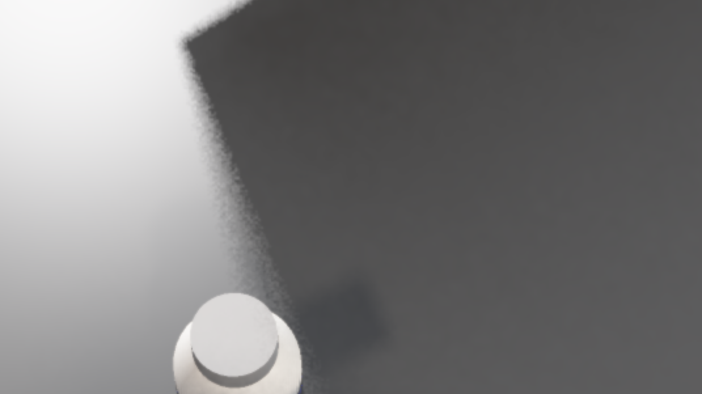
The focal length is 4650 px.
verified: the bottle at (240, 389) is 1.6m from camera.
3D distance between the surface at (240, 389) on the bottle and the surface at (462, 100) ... 0.2m
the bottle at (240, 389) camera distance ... 1.6m
